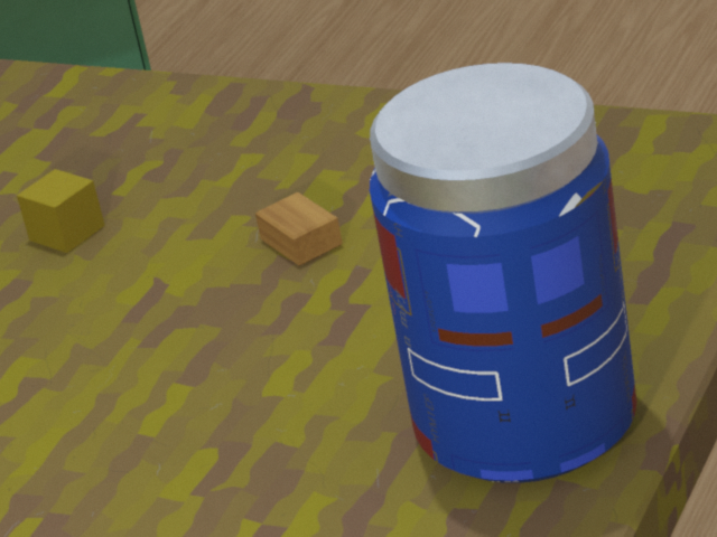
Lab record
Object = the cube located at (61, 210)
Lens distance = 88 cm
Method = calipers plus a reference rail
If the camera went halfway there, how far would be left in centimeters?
It works out to 44 centimetres.

